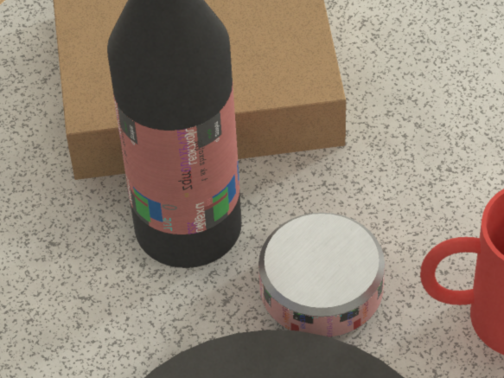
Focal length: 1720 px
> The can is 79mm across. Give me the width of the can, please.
79mm
